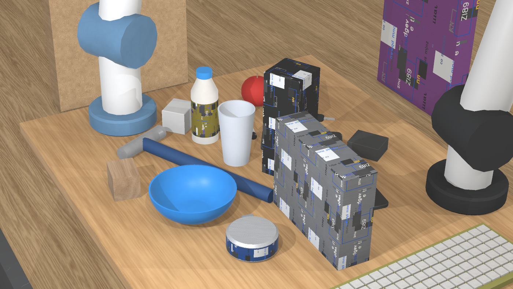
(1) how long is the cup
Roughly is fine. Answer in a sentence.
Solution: I'd put the cup at 12 cm.
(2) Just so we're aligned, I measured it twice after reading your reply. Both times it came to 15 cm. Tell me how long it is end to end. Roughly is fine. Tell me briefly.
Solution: From what you told me, 15 cm.
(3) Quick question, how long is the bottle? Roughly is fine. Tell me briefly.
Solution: 19 cm end to end.
